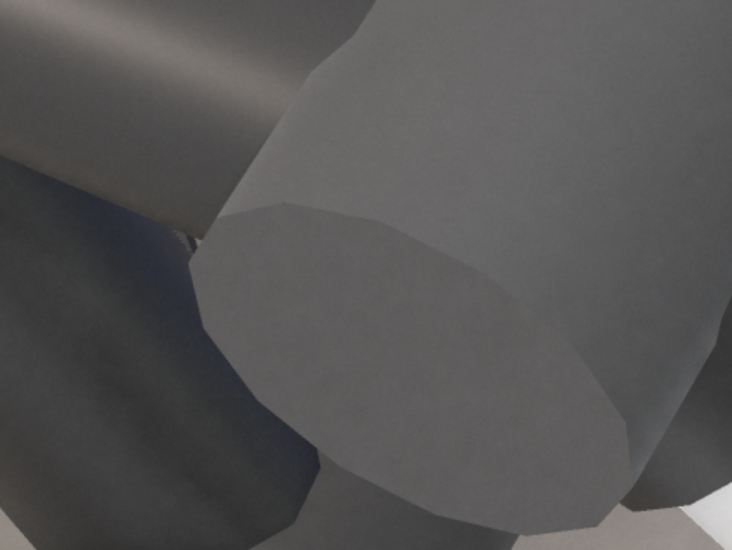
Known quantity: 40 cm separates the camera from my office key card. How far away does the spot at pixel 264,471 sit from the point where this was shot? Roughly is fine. 133 cm
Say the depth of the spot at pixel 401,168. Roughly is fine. 105 cm
